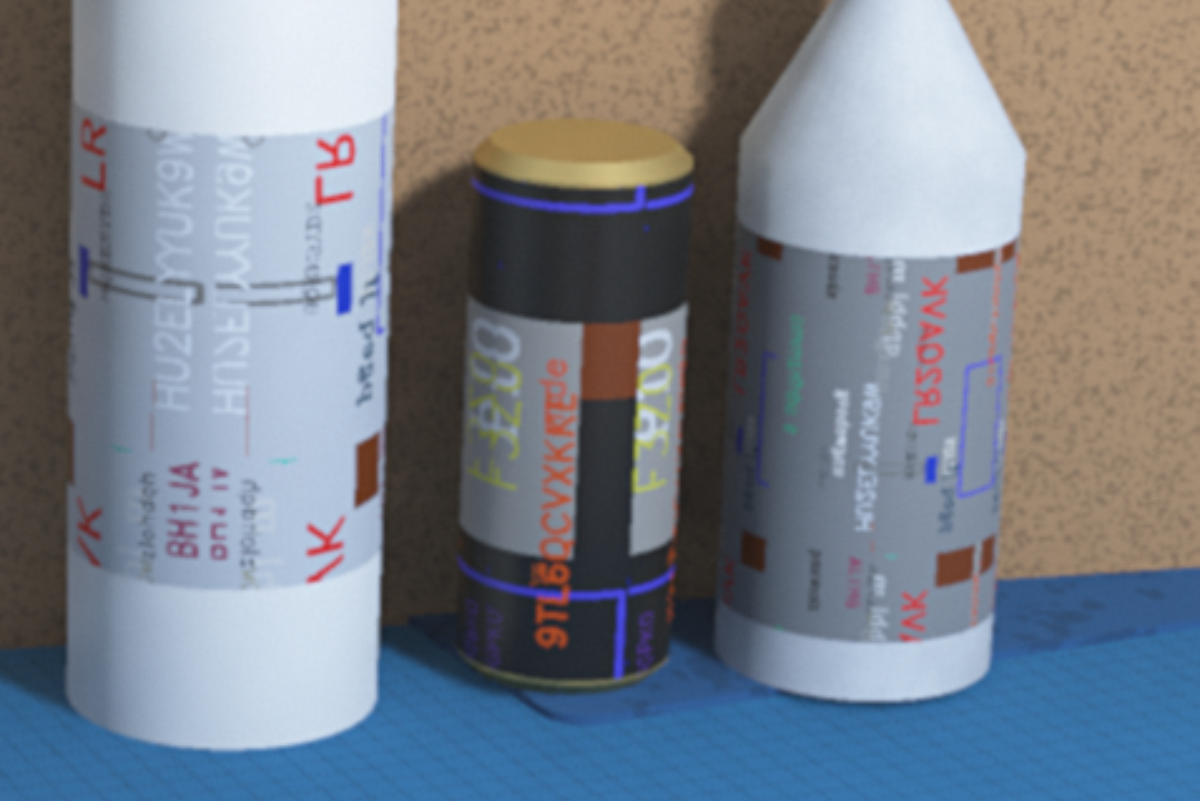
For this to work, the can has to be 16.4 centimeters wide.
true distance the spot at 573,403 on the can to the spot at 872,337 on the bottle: 7.3 centimeters
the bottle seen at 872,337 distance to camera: 107.5 centimeters
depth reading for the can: 107.6 centimeters
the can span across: 5.1 centimeters
